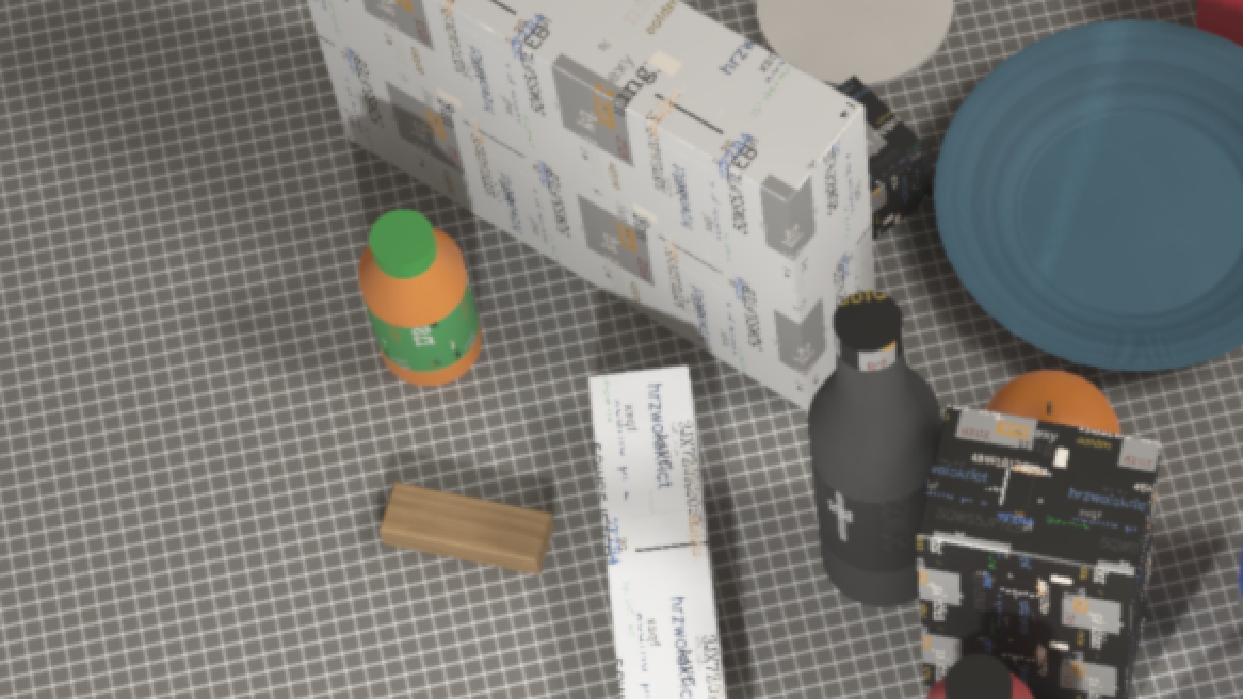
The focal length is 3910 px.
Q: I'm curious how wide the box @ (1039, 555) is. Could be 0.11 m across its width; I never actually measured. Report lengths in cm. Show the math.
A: Distance from the camera ≈ 168.7 cm
Edges: (918, 541), (1148, 583)
Span in pixels = √((1148 - 918)² + (583 - 541)²) = 234 px
Real span = distance from the camera × span in pixels / focal length = 168.7 × 234 / 3910 = 10.1 cm
